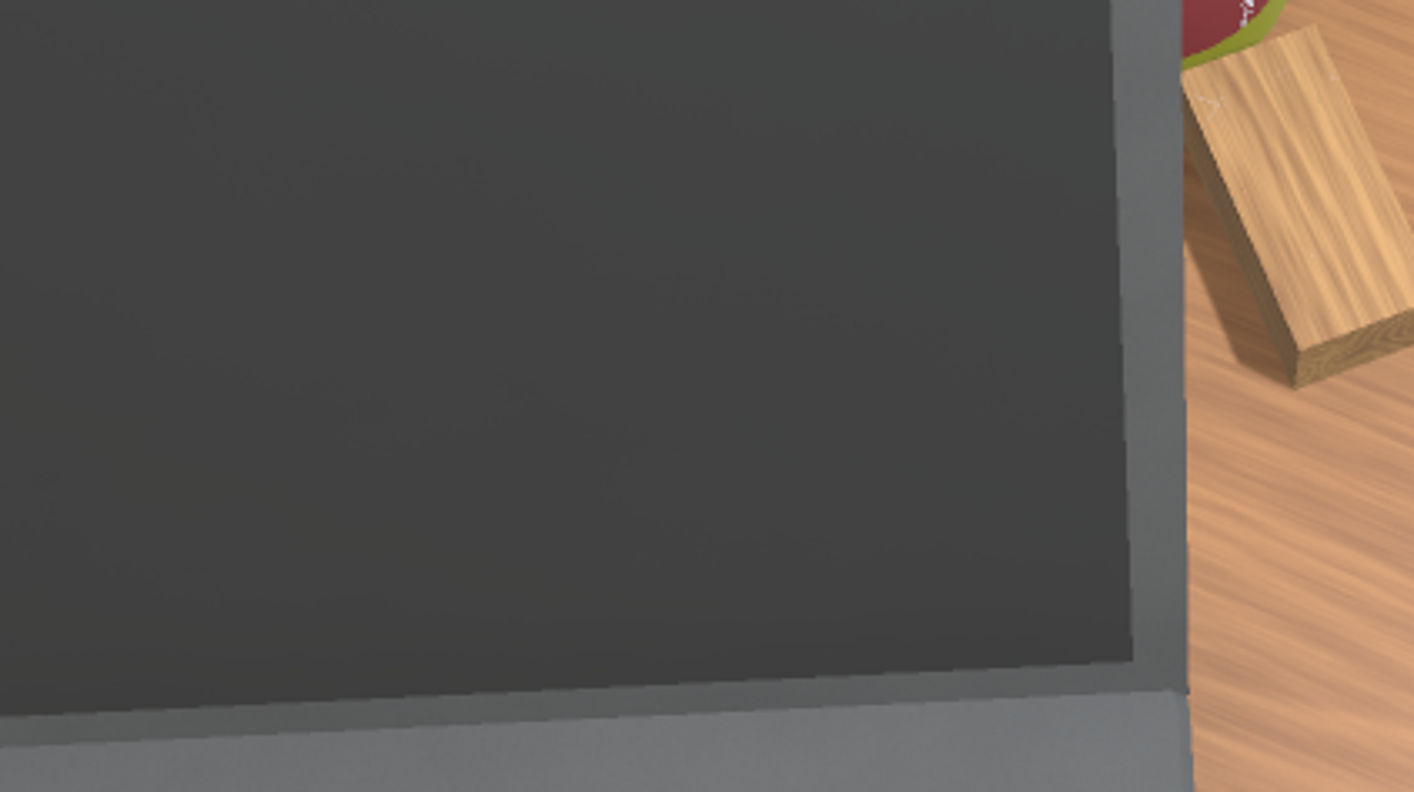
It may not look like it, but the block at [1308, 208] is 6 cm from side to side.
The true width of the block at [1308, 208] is 6 cm.
